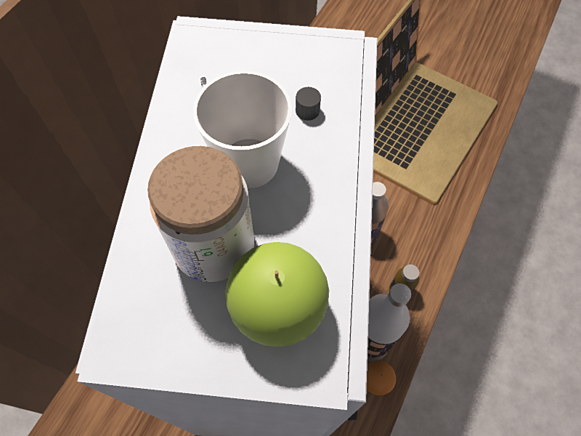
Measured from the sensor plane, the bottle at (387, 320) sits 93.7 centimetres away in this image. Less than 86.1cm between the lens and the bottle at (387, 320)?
no
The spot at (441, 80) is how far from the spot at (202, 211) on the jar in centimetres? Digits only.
128.6
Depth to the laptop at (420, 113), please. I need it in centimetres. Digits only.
146
